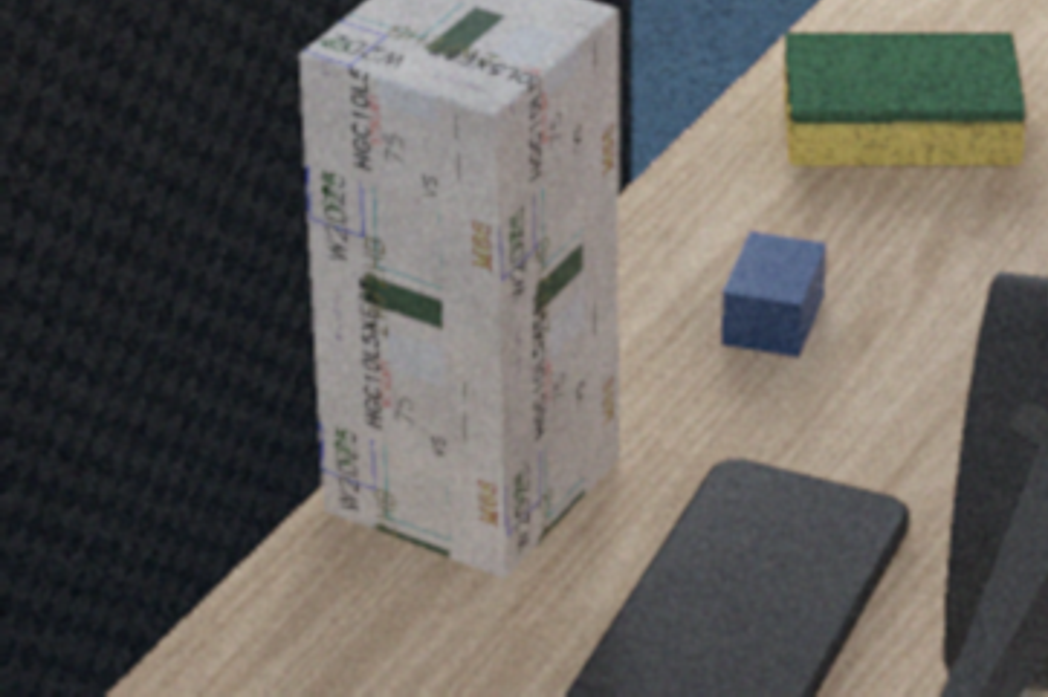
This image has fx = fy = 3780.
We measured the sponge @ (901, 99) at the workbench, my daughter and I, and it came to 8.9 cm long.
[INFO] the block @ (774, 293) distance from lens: 130.9 cm.
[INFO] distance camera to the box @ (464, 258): 115 cm.
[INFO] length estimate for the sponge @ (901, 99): 8.9 cm.
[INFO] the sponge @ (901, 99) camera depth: 141.3 cm.
